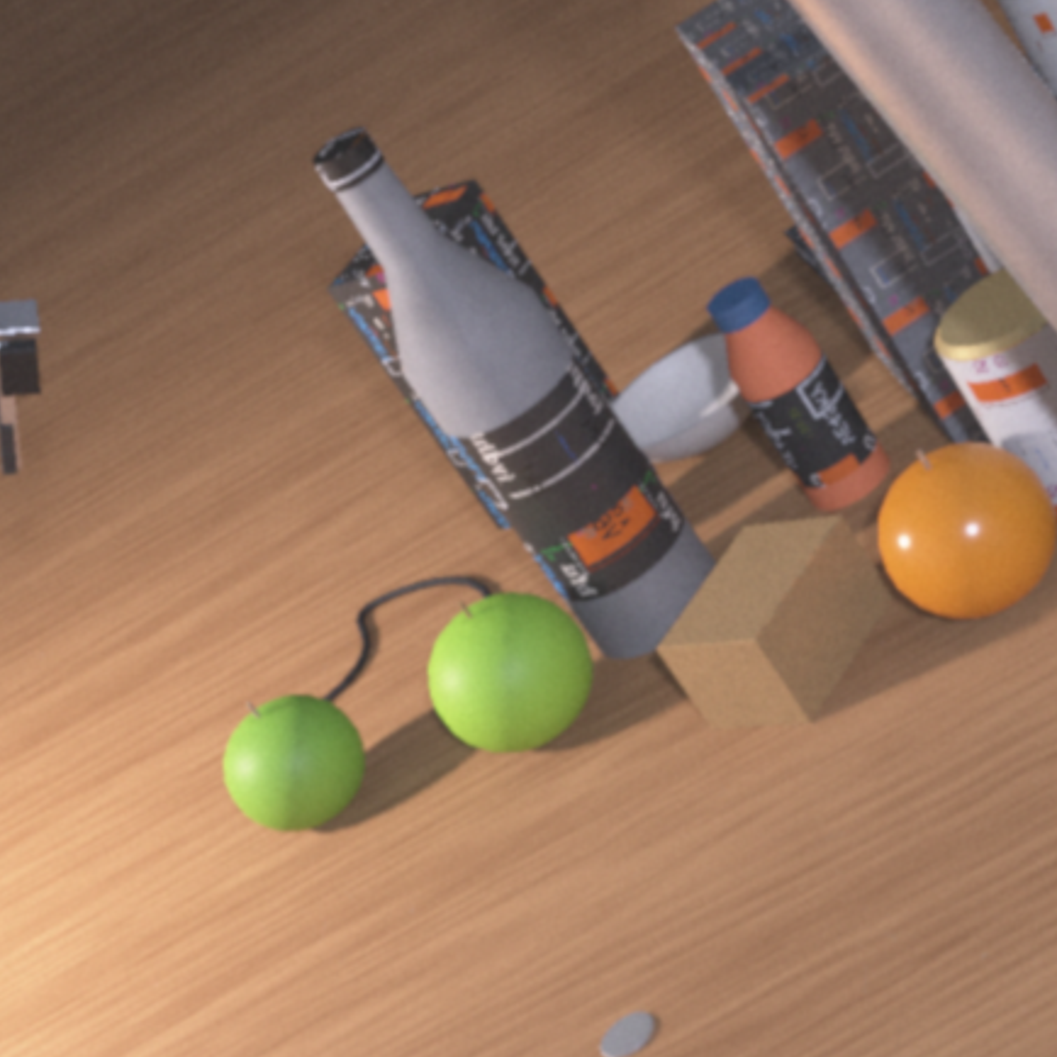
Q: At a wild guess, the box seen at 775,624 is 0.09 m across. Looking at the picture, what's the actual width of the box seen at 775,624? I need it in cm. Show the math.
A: Distance from the camera ≈ 147.3 cm
Opposite edges: (711, 575), (844, 670)
Apparent size = √((844 - 711)² + (670 - 575)²) = 163 px
Focal length ≈ 3090 px
Physical size = distance from the camera · apparent size / focal length = 147.3 · 163 / 3090 = 7.8 cm
